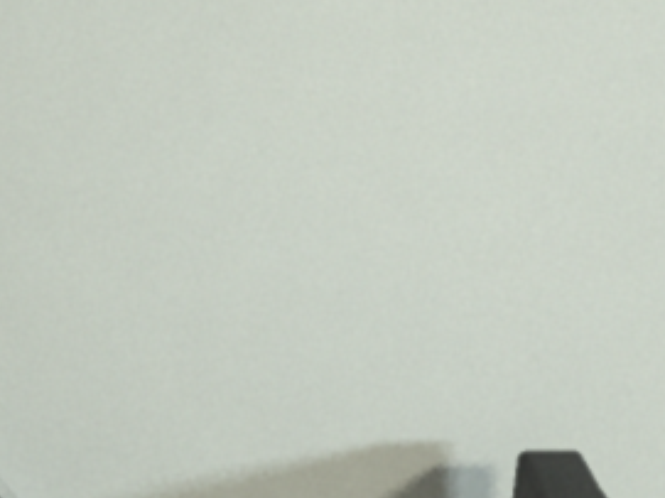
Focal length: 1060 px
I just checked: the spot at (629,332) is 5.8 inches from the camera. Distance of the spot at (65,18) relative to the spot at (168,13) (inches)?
0.5 inches.
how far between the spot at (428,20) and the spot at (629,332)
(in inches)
2 inches.
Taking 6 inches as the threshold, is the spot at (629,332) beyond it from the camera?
No.
